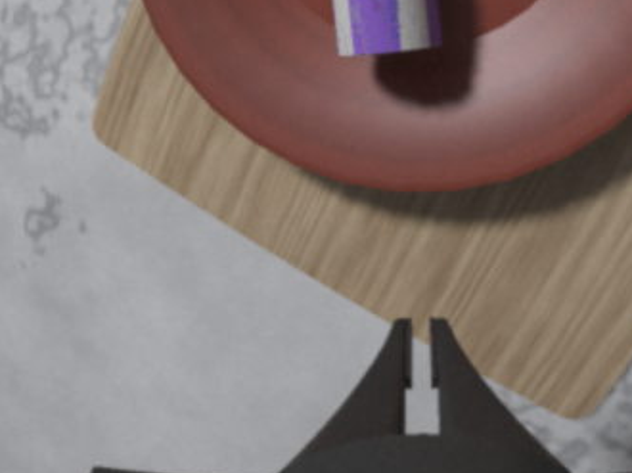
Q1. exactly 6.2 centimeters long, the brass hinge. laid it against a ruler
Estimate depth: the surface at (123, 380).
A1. 34.3 centimeters.

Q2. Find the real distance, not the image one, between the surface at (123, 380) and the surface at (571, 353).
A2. 21.1 centimeters.

